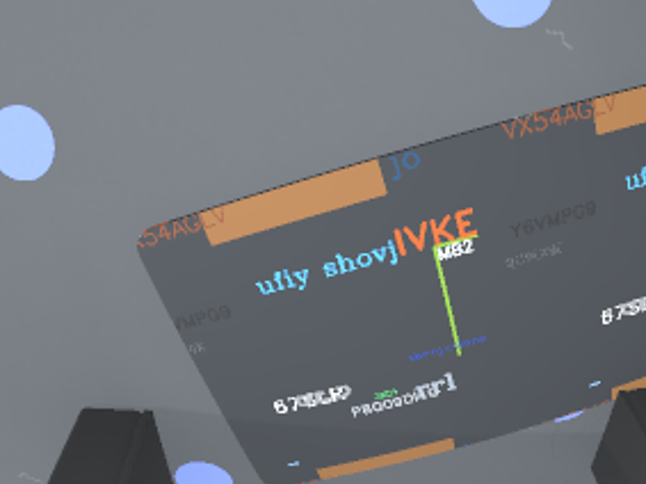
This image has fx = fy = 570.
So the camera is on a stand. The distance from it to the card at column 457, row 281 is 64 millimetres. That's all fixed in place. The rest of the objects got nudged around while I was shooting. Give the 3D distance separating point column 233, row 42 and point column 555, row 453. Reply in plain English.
Straight line: 72 millimetres.
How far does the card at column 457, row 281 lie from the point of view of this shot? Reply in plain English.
No need to estimate: it's 64 millimetres.
